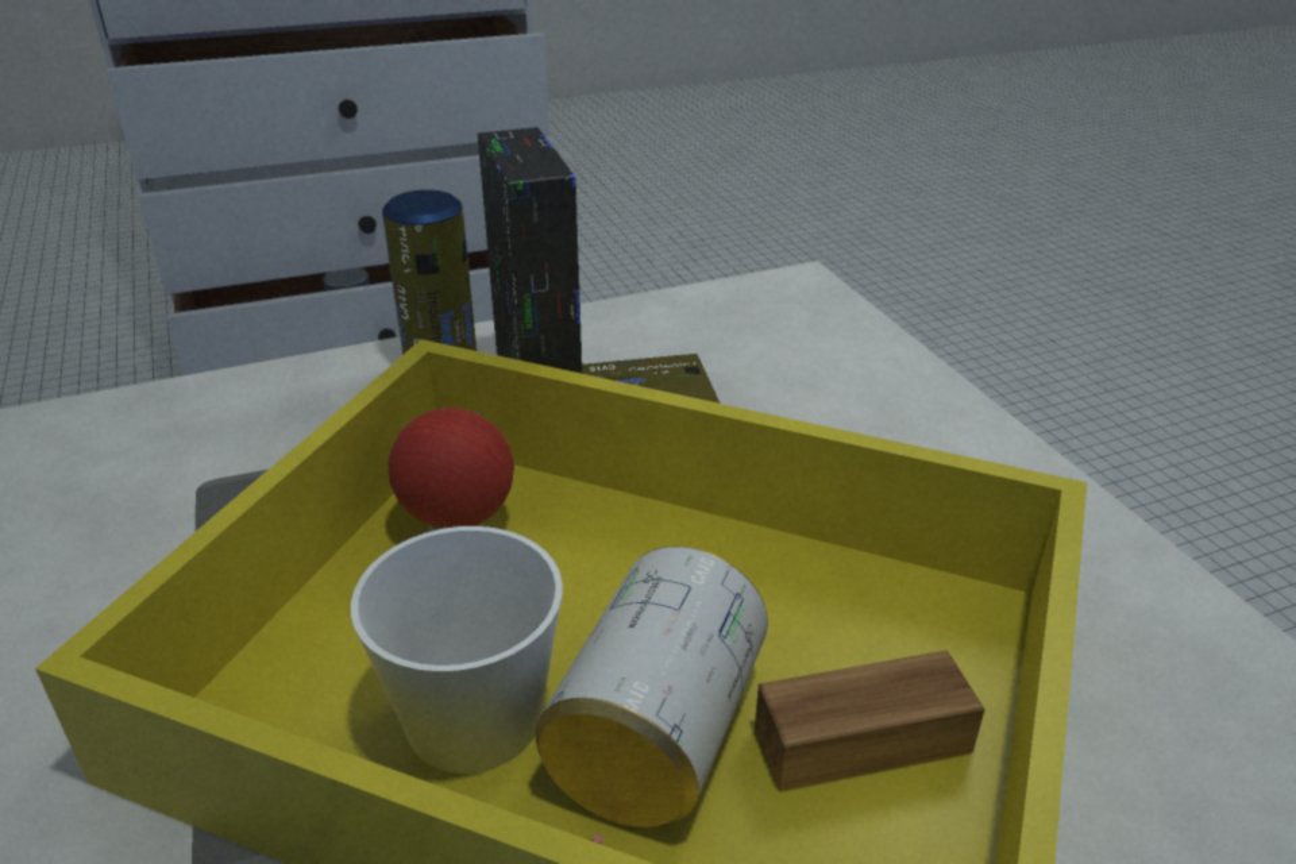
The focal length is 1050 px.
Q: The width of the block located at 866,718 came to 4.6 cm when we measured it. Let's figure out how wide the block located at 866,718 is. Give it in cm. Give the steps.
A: Real size ~ 4.6 cm (as stated)
There's nothing to calculate: the width is 4.6 cm.
